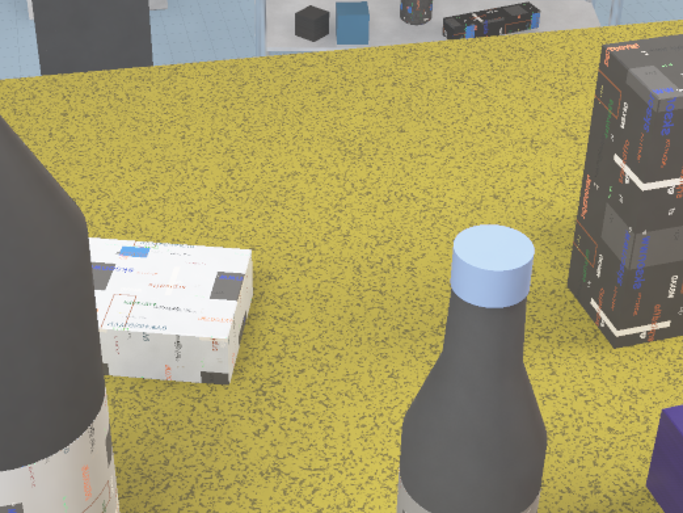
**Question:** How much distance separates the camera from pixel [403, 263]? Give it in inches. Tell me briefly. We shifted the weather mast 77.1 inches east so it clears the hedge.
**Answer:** Roughly 34.9 inches.

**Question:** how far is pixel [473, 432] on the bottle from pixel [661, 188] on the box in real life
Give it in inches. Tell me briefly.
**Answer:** 11.2 inches or so.

